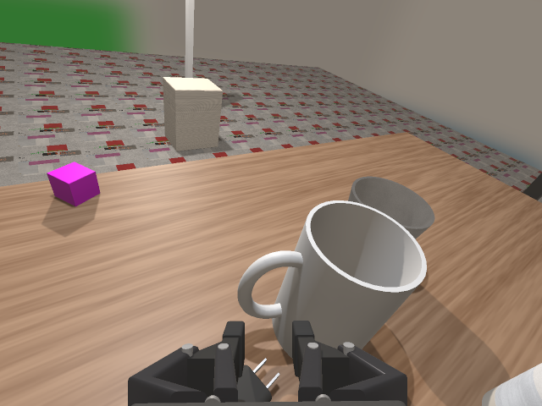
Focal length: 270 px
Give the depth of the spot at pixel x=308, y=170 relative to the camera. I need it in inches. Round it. 18
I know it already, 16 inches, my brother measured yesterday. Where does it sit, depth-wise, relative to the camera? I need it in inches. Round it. 16
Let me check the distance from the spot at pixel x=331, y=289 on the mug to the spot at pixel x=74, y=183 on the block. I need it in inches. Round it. 10
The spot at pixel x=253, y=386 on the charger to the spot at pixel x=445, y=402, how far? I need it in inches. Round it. 5
